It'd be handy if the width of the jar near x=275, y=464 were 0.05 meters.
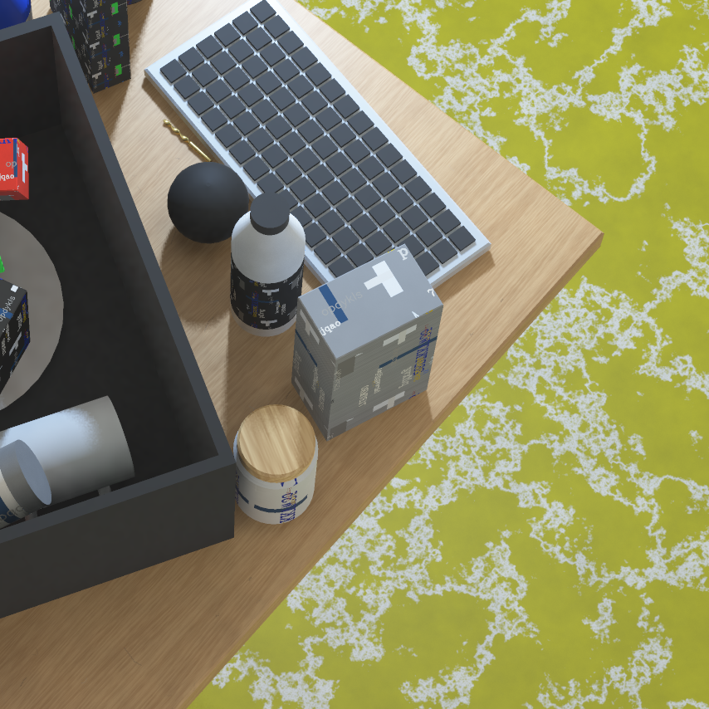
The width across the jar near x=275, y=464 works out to 0.06 meters.
